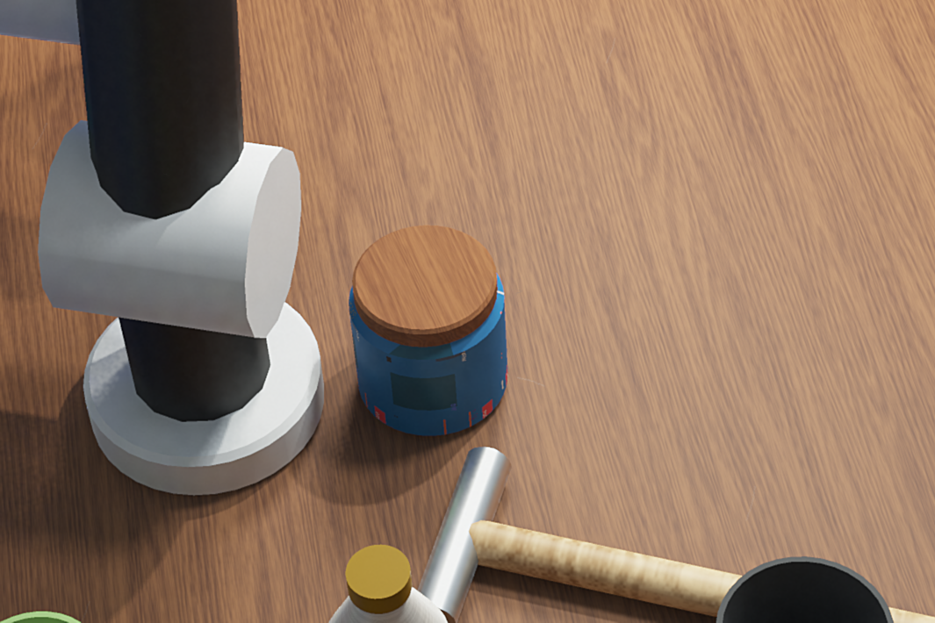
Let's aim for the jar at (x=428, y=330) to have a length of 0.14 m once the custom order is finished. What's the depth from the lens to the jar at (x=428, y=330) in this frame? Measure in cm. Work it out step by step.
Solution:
True size ≈ 12.2 cm
Edge pixels: (418, 225), (439, 434)
Size in pixels = sqrt((439 - 418)^2 + (434 - 225)^2) = 210 px
Focal length ≈ 2430 px
Distance = focal length * true size / size in pixels = 2430 * 12.2 / 210 = 141.2 cm
